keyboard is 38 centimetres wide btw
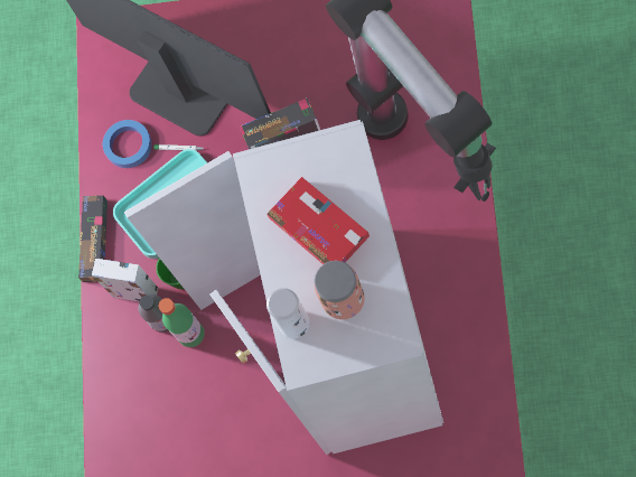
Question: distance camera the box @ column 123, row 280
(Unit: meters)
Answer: 3.04 metres

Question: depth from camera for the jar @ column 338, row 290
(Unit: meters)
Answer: 2.38 metres

